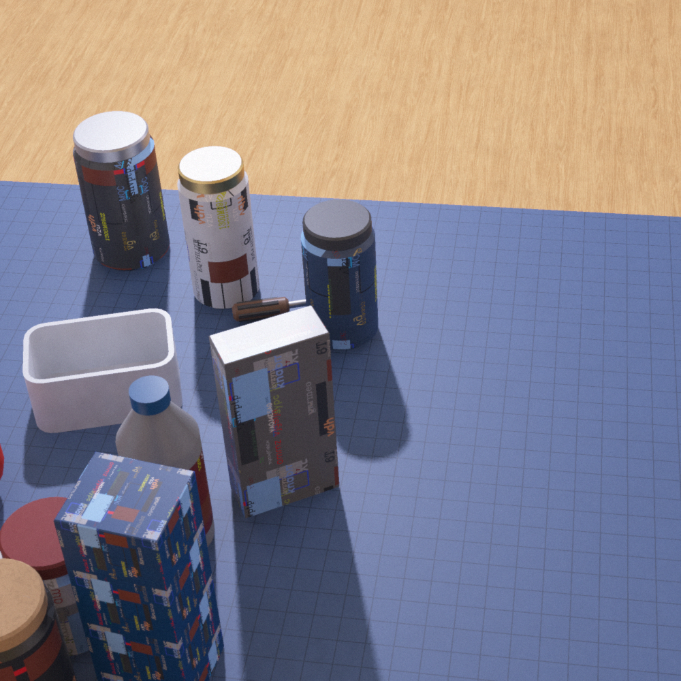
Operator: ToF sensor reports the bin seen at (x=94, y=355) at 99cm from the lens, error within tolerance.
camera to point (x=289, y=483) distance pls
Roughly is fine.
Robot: Approximately 88cm
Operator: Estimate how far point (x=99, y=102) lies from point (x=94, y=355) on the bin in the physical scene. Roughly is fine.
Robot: Approximately 144cm
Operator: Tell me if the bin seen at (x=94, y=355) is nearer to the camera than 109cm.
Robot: Yes
